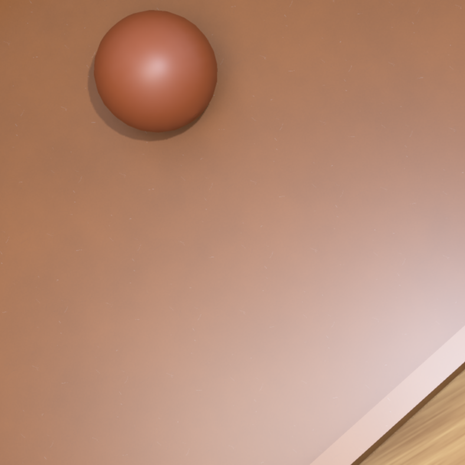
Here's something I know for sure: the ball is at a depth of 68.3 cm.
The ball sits 68.3 cm from the camera.
